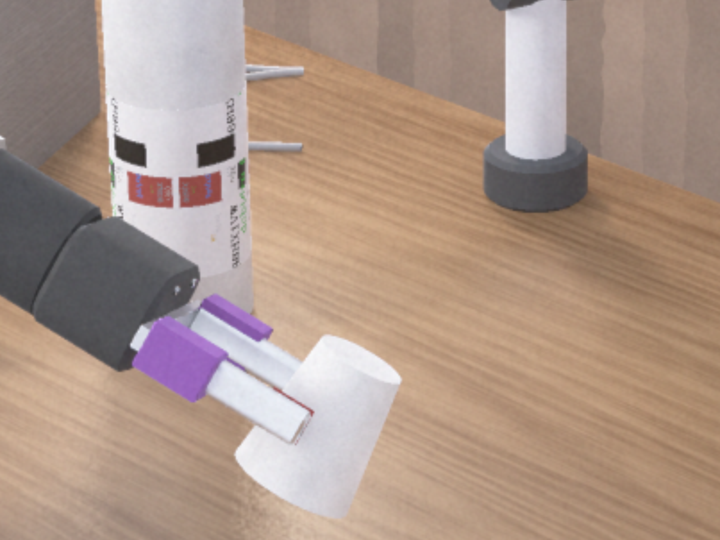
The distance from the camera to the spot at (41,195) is 6 ft.
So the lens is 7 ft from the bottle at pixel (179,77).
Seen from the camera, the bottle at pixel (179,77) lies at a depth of 7 ft.
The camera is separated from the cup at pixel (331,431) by 6 ft.
